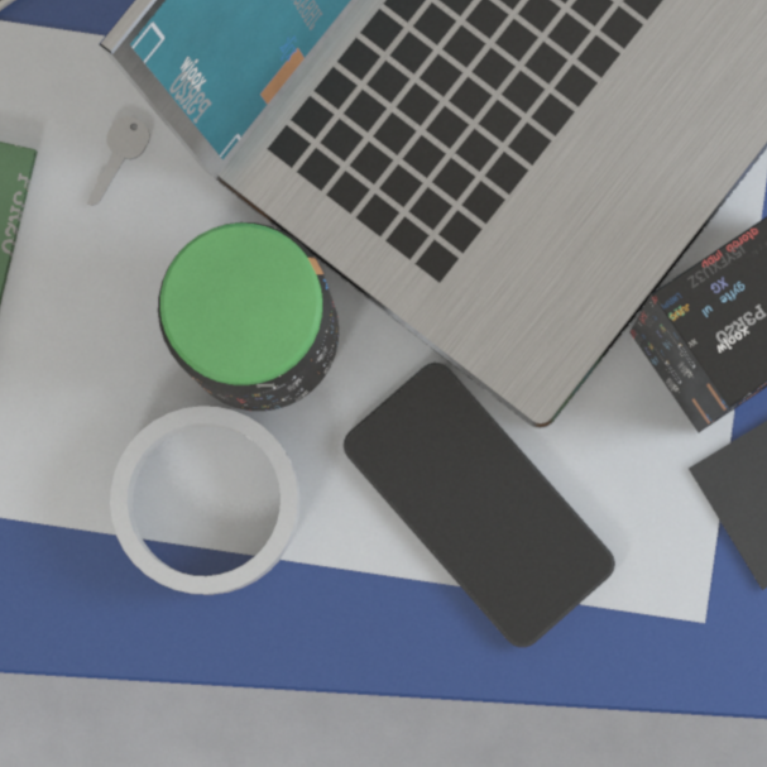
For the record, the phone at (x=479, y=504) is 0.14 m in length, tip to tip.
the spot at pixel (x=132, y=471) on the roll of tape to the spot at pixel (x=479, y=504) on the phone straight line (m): 0.17
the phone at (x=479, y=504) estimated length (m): 0.14
